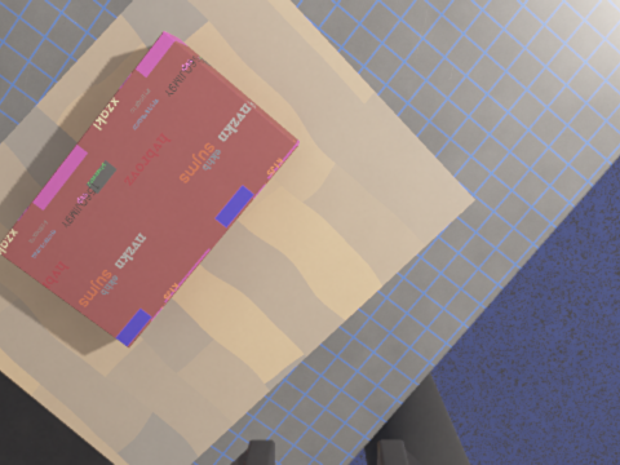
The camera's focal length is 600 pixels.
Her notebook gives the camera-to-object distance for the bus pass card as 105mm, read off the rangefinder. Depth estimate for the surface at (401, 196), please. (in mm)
Around 425mm.
